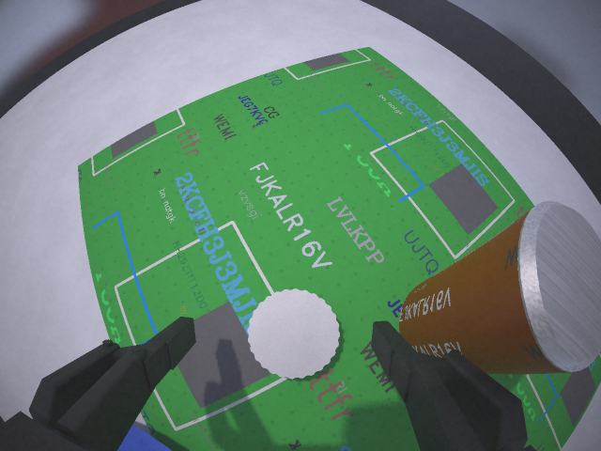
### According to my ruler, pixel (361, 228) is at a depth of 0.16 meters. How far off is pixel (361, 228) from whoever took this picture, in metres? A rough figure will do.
0.16 meters

